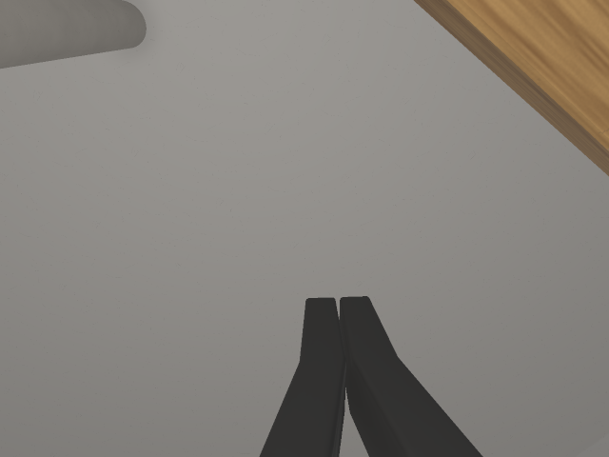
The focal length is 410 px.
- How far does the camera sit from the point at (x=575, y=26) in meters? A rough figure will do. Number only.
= 0.11
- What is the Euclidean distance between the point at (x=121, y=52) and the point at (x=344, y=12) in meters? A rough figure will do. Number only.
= 0.49
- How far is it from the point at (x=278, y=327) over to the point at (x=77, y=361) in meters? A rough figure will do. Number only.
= 0.62
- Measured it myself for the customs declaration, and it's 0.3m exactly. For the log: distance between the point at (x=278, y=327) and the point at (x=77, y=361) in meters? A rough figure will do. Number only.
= 0.3
